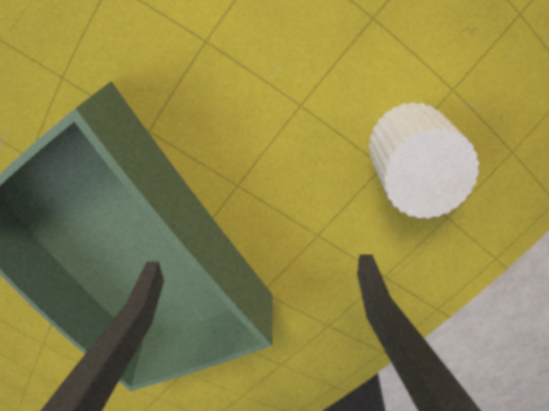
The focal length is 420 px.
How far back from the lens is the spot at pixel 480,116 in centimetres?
16.8

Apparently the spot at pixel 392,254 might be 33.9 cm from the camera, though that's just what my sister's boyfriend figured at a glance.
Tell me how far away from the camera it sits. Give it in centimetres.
20.7

